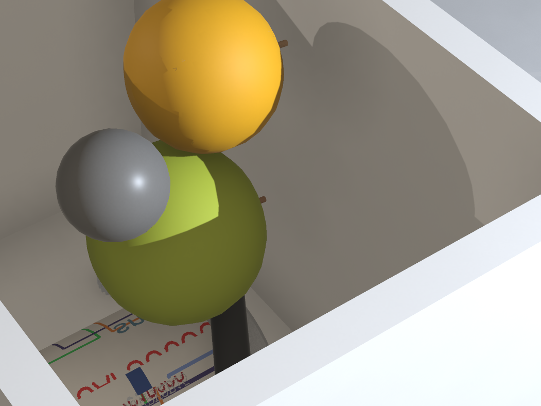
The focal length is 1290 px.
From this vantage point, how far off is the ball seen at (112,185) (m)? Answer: It's 0.432 metres away.
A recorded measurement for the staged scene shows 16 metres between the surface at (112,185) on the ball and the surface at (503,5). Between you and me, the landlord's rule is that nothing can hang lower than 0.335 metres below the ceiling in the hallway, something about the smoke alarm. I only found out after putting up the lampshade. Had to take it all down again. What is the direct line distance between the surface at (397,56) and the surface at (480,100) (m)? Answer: About 0.042 metres apart.
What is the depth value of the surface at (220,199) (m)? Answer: The depth is 0.473 metres.
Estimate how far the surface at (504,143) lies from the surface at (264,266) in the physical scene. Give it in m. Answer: They're about 0.215 metres apart.
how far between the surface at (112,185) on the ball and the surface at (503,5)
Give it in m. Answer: About 0.452 metres, going by the photo. Is 16 metres a typo?
